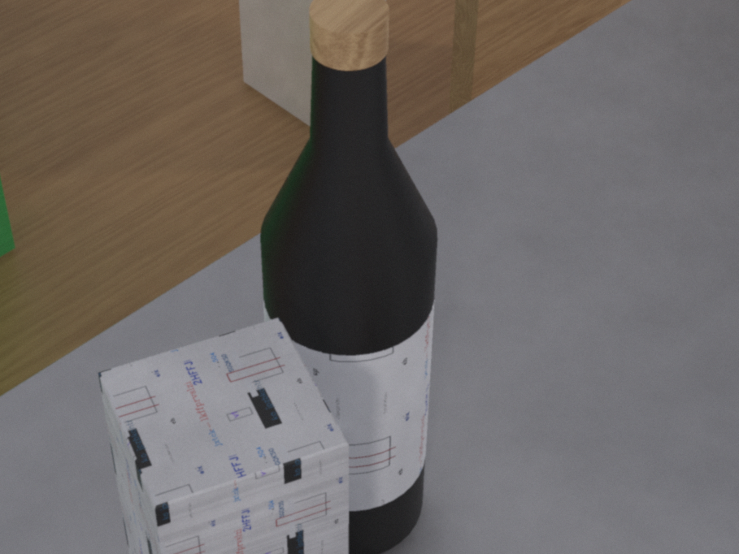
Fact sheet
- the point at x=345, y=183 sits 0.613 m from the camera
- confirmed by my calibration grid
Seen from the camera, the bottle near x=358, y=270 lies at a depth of 0.627 m.
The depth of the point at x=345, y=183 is 0.613 m.
